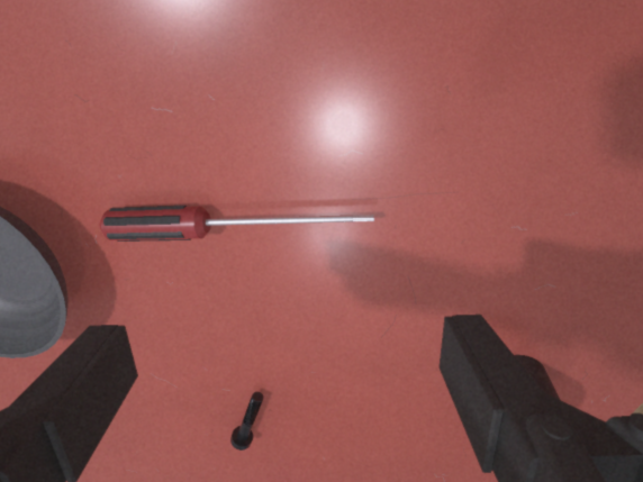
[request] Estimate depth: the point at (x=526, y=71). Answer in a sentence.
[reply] The camera is separated from the point at (x=526, y=71) by 15.3 centimeters.
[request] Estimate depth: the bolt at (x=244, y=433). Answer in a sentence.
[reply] The z-distance from the camera to the bolt at (x=244, y=433) is 26.5 centimeters.
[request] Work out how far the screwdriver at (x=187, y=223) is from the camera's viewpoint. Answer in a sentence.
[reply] The depth of the screwdriver at (x=187, y=223) is 18.6 centimeters.
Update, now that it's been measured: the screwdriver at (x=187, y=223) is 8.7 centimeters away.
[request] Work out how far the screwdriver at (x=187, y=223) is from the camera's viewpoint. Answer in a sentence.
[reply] Seen from the camera, the screwdriver at (x=187, y=223) lies at a depth of 8.7 centimeters.
